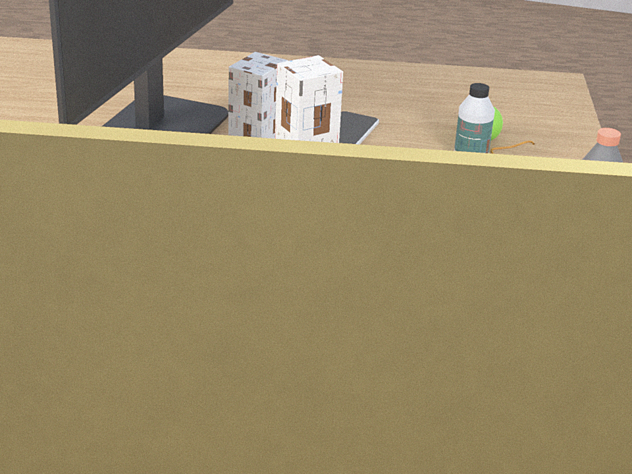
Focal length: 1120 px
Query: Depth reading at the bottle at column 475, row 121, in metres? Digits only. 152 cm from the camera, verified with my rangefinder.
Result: 1.52
